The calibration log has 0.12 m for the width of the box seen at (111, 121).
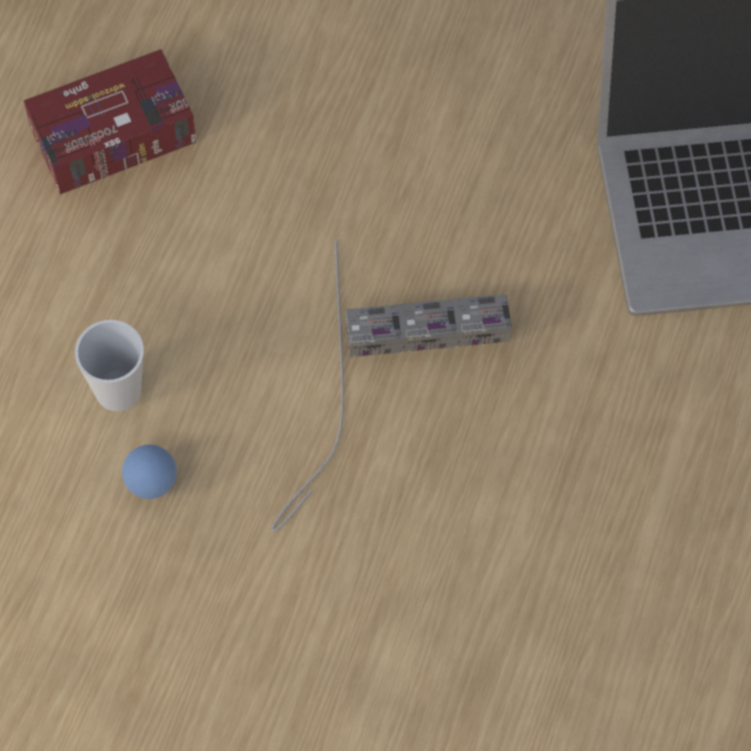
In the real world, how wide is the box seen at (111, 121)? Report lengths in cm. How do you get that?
Actual span = 12.0 cm (given)
So the width is 12.0 cm.
